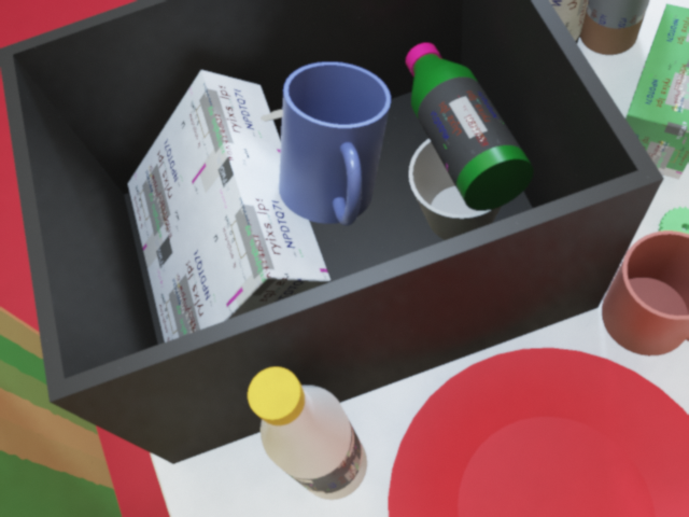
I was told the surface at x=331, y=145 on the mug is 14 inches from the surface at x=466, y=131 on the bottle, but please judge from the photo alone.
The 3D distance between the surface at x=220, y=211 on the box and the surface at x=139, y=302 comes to 6 inches.
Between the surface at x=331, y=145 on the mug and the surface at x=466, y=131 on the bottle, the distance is 5 inches.
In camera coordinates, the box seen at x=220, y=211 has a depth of 23 inches.
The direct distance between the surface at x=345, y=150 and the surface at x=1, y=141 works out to 54 inches.
